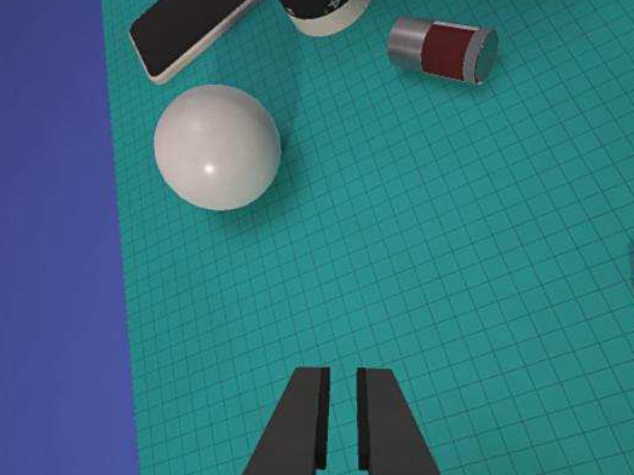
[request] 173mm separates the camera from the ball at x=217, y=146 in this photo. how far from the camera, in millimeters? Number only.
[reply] 173
